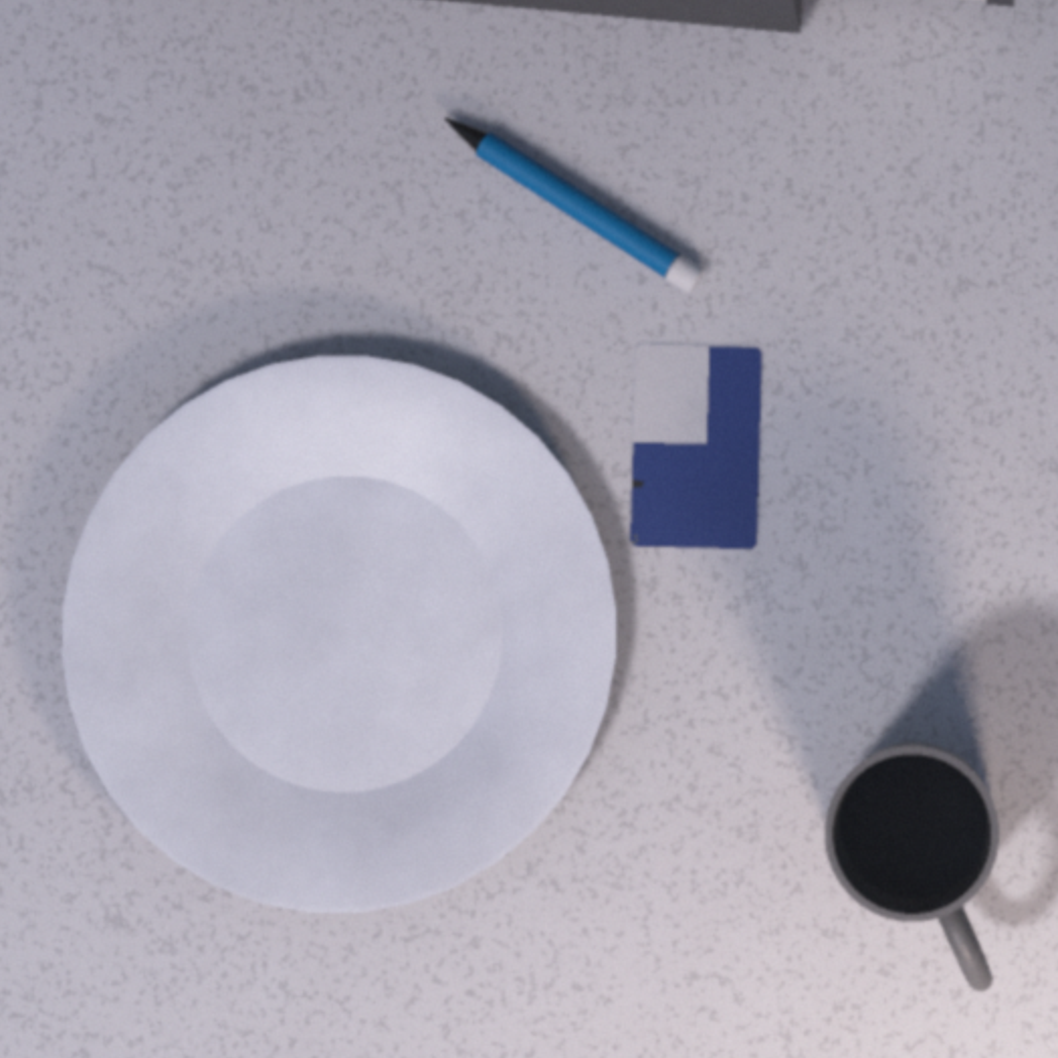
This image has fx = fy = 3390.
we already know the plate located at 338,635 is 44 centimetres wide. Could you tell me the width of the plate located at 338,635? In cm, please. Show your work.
Real span ≈ 44.0 cm (given)
Answer: 44.0 cm
